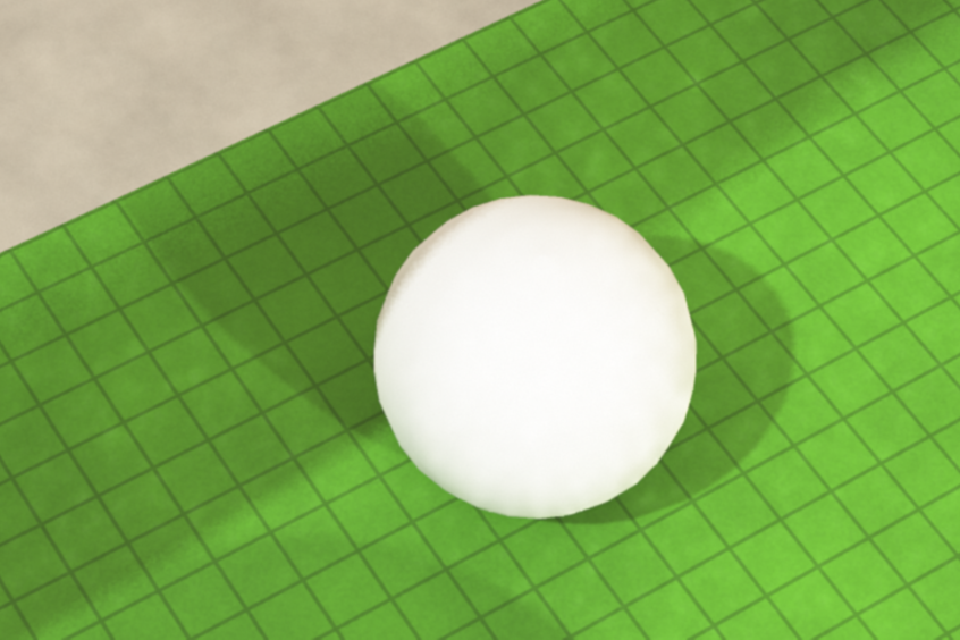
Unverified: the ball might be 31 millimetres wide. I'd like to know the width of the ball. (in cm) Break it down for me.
Depth ≈ 41.2 cm
Endpoints: (375, 356), (695, 356)
Apparent size = 695 − 375 = 320 px
Focal length ≈ 2840 px
Physical size = depth × apparent size / focal length = 41.2 × 320 / 2840 = 4.6 cm
